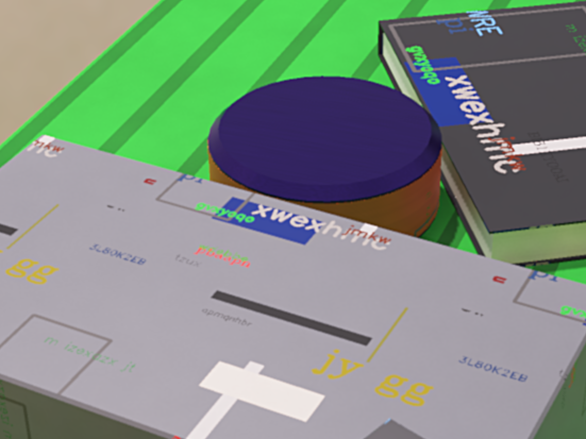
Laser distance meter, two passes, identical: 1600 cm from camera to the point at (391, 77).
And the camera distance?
I think there's been a mix-up: it looks like 62.3 cm, not 1600 cm.
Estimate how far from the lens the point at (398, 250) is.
about 36.1 cm
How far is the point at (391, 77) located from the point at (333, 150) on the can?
about 12.3 cm
